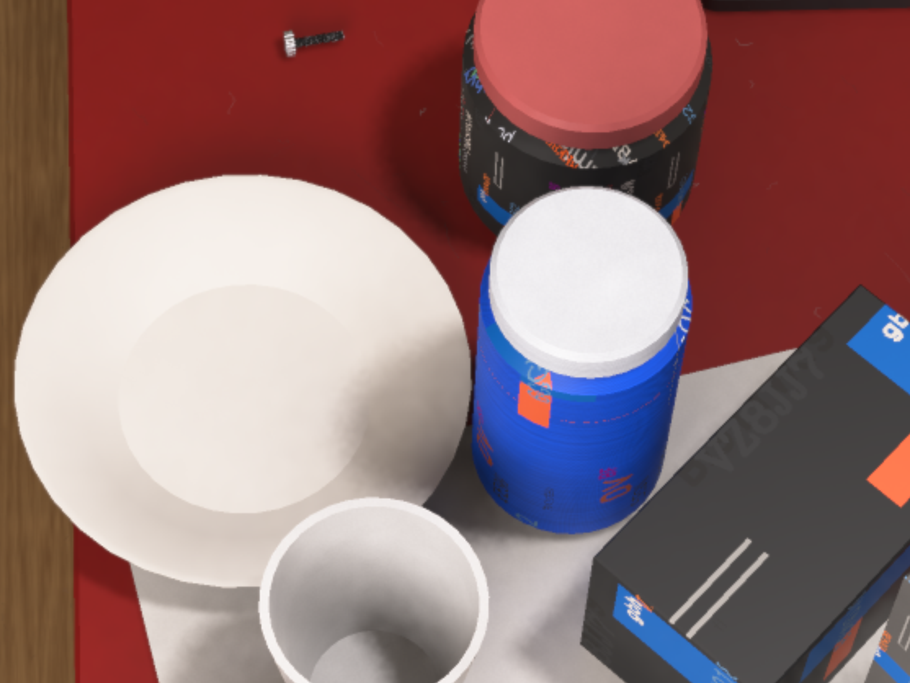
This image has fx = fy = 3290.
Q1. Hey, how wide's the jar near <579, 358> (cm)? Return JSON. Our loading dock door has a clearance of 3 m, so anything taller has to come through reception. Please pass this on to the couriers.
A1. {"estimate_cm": 6.4}

